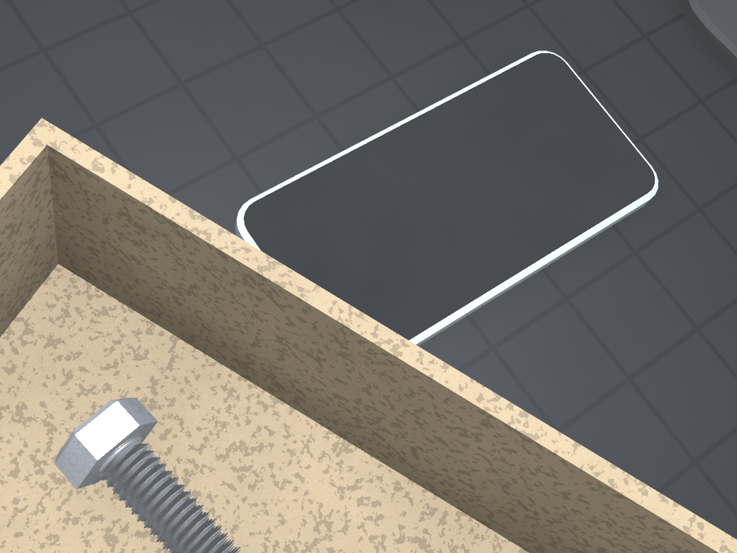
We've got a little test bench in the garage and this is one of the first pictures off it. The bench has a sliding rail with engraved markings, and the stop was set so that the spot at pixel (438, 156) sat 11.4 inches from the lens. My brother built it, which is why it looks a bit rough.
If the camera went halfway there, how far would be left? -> 5.7 inches
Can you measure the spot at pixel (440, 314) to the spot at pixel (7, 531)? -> about 4.4 inches
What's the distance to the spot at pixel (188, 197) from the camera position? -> about 10.9 inches
